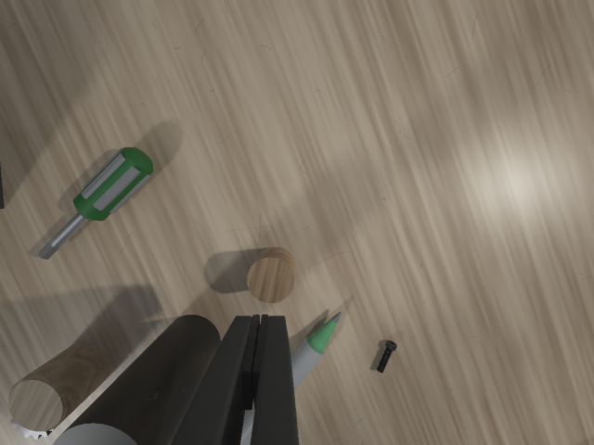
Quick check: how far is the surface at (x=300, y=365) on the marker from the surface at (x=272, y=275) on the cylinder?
5.8 cm
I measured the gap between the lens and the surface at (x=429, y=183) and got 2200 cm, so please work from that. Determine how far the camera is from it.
I think there's been a mix-up: it looks like 16.9 cm, not 2200 cm.
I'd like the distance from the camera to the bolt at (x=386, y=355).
17.6 cm
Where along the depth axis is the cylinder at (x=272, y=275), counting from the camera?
14.9 cm
